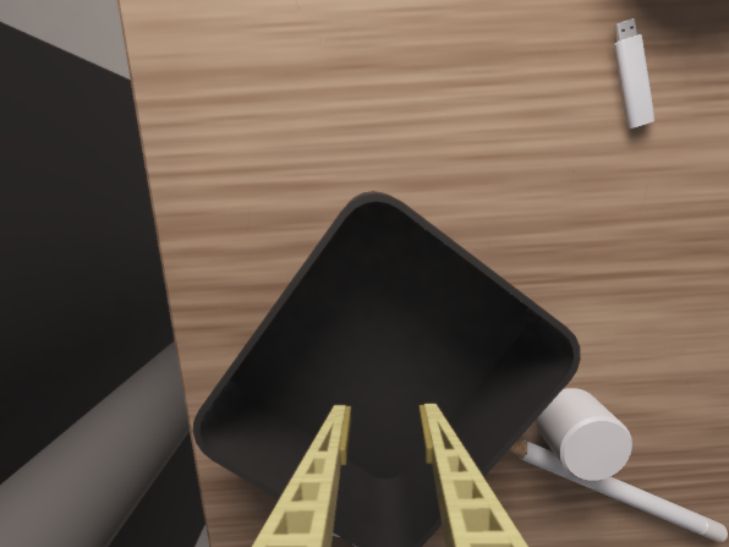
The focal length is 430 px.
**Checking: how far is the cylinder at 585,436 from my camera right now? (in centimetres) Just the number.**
18.7

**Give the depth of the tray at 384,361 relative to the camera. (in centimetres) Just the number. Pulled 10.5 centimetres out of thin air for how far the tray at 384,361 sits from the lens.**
20.8

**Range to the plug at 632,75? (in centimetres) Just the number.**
17.9

